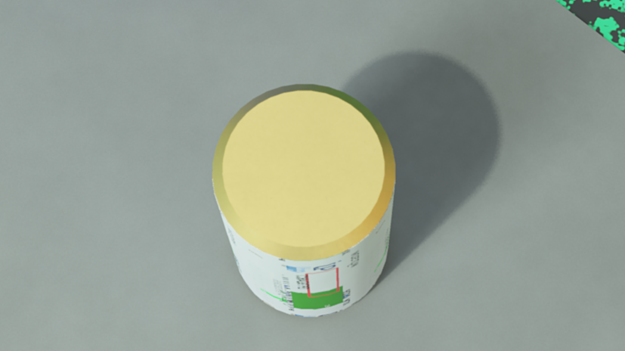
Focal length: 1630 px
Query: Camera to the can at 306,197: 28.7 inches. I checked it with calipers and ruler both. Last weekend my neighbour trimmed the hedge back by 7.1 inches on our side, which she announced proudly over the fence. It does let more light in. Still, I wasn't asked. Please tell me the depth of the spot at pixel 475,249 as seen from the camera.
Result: It's 34.6 inches away.
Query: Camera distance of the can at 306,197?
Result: The camera is 28.7 inches from the can at 306,197.
